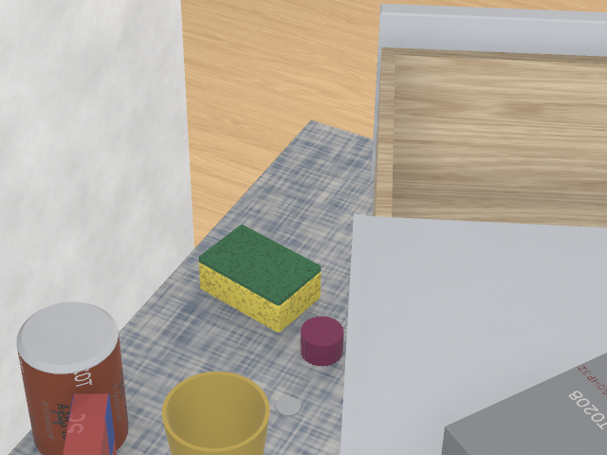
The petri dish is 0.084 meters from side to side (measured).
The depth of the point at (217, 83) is 2.5 meters.
